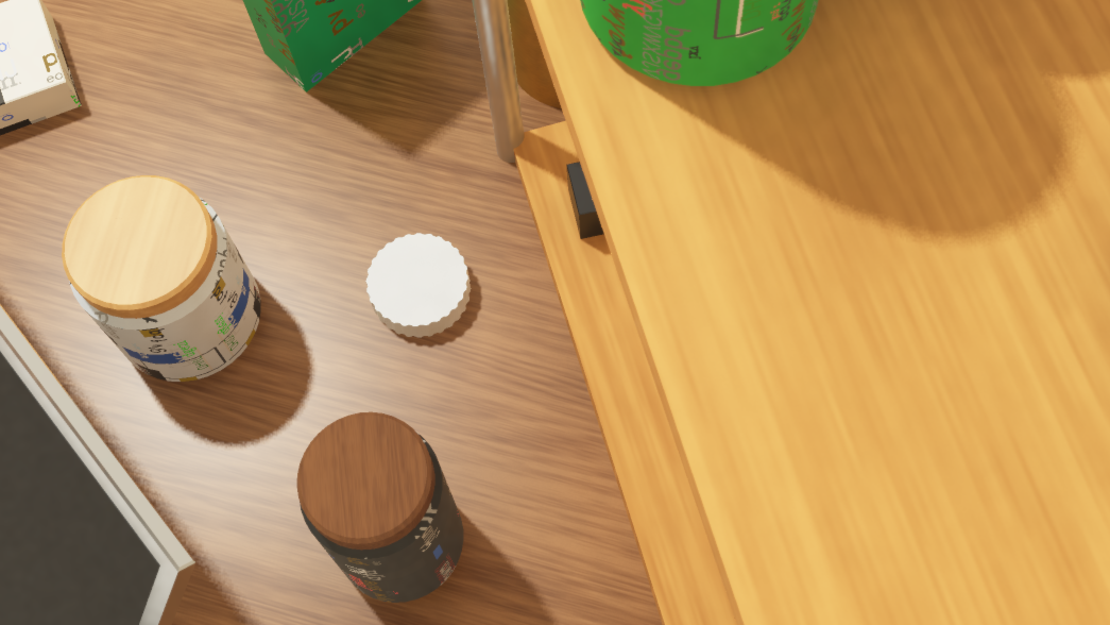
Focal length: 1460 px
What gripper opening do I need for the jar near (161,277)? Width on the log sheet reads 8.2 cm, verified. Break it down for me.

Real span ≈ 8.2 cm (from the question)
So the width is 8.2 cm.
